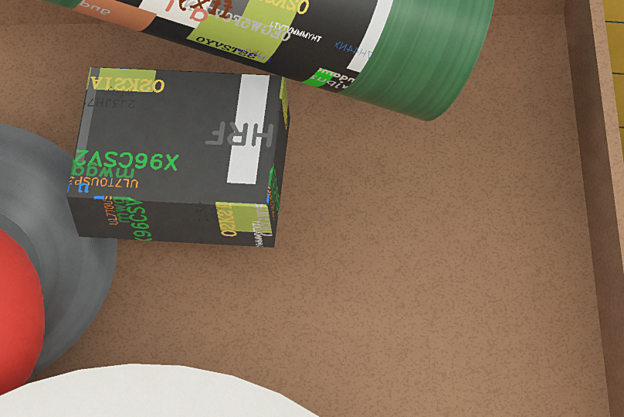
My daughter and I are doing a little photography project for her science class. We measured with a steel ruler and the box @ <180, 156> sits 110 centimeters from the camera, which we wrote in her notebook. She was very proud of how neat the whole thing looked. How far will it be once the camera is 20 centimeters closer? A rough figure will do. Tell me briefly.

That comes to 90 centimeters.

